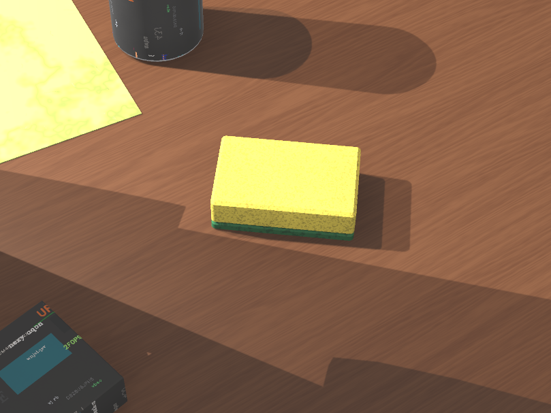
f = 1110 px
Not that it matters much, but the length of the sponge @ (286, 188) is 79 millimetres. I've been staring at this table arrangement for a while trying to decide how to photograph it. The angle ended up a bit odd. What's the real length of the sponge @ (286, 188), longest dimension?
79 millimetres
